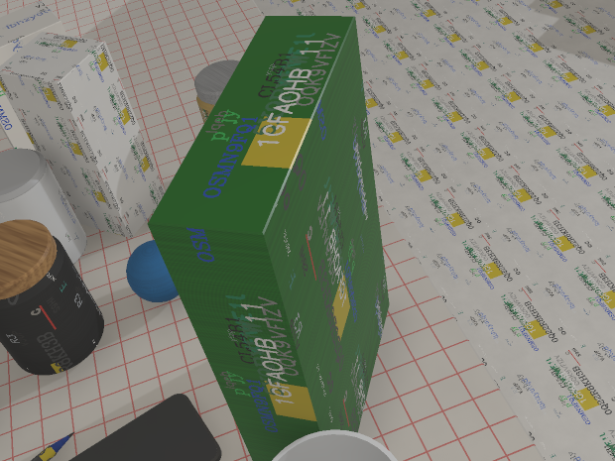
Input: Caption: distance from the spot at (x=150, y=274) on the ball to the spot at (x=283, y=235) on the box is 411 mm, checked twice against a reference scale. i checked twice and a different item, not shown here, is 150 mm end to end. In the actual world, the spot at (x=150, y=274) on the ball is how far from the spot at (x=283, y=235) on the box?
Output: 411 mm
